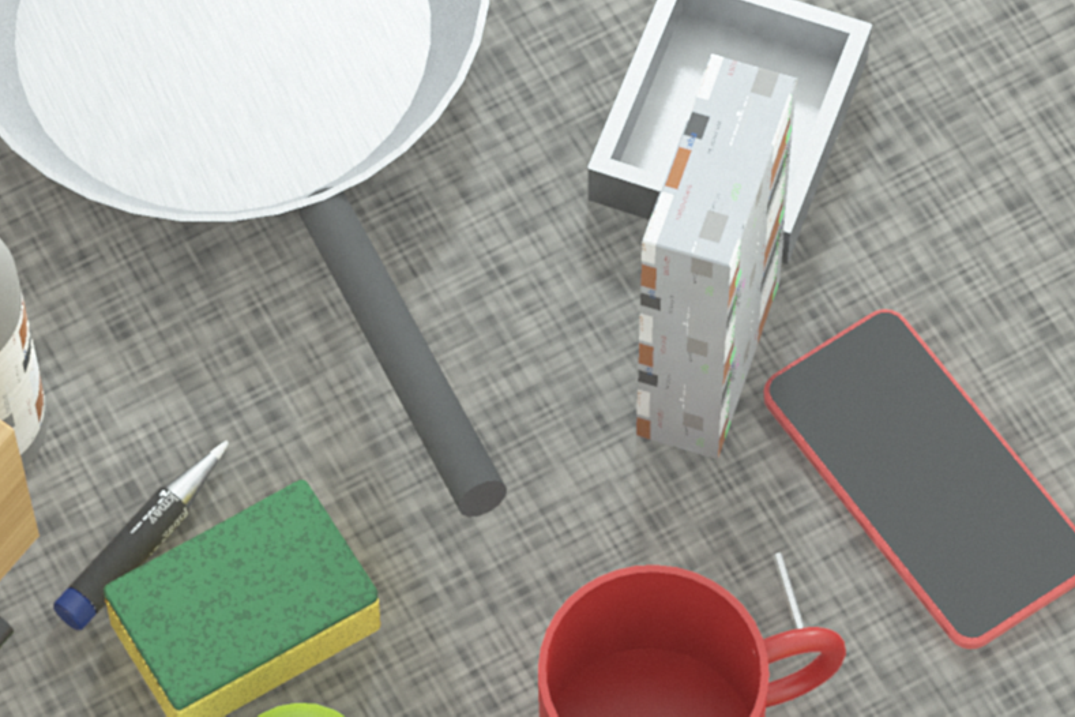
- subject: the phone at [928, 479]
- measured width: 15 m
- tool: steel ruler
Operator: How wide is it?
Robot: 15 m can't be right. It looks like about 0.07 m.
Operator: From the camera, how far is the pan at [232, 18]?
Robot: 2.09 m.
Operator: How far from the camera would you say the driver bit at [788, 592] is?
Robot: I'd say 1.94 m.
